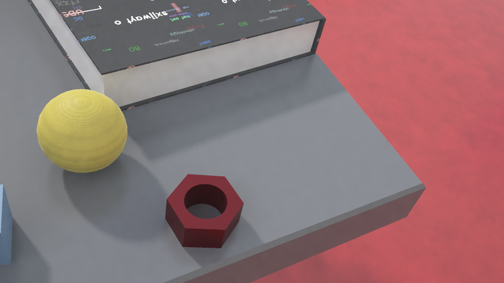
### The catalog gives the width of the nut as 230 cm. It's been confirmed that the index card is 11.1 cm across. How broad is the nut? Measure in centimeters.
That 230 cm doesn't fit this picture. I'd estimate 2.9 cm.

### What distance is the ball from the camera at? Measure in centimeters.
Roughly 19.4 cm.

